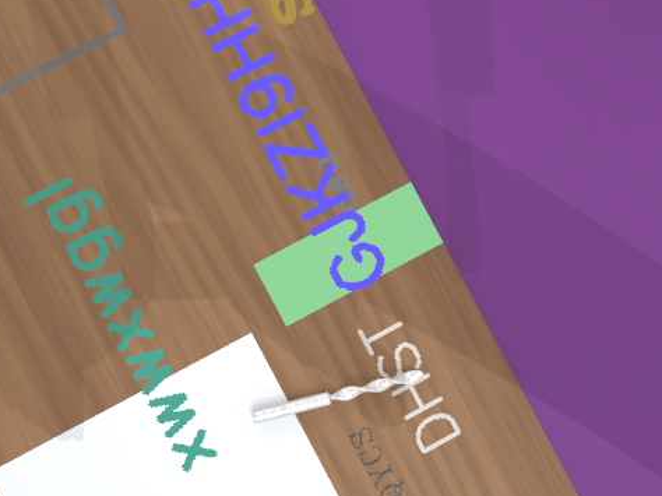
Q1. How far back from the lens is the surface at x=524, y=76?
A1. Looks like 23.3 cm.

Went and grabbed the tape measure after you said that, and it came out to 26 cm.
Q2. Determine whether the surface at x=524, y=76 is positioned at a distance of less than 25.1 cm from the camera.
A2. No

